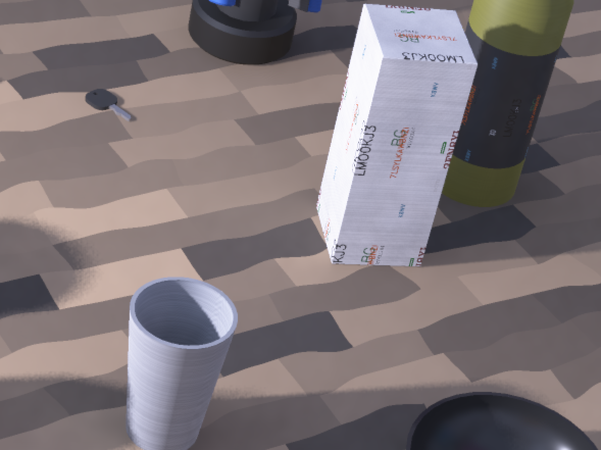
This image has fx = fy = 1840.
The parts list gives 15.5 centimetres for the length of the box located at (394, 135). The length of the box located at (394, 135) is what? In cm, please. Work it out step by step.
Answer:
Real size ≈ 15.5 cm (your figure)
There's nothing to calculate: the length is 15.5 cm.
